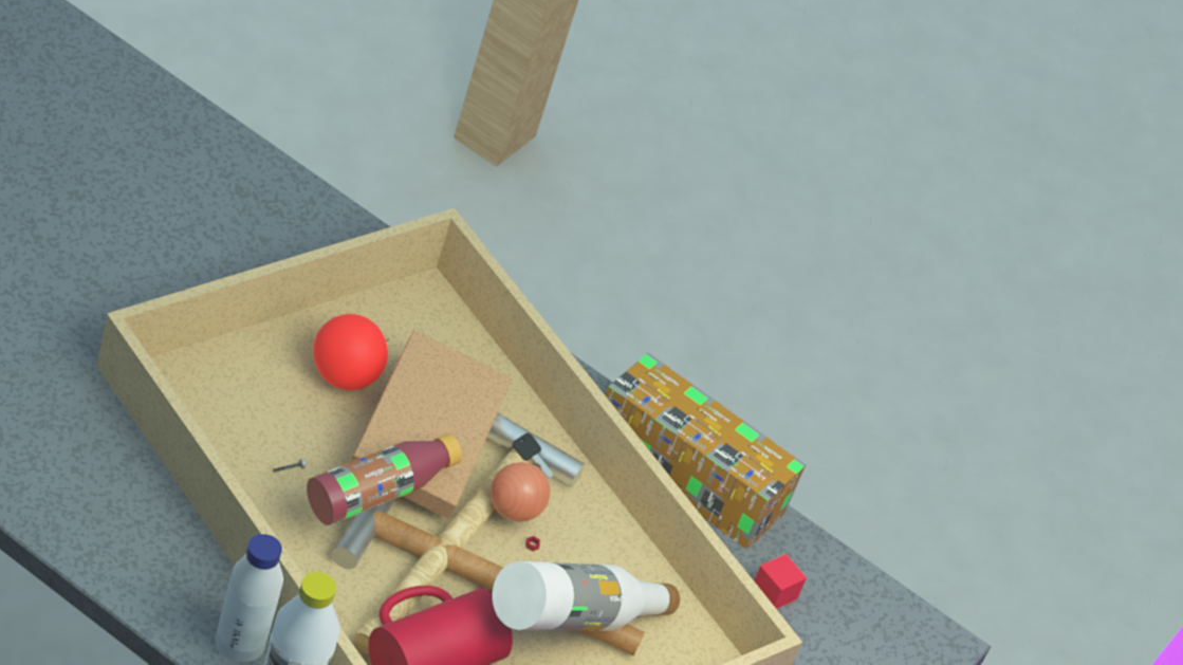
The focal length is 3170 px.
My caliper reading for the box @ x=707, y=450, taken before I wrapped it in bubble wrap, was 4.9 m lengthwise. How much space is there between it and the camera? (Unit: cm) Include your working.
4.9 m can't be right, so I'll go by the picture.
Physical span ≈ 20.9 cm
Edge pixels: (608, 387), (783, 512)
Span in pixels = √((783 - 608)² + (512 - 387)²) = 215 px
Distance from the camera = focal length × physical span / span in pixels = 3170 × 20.9 / 215 = 308.2 cm
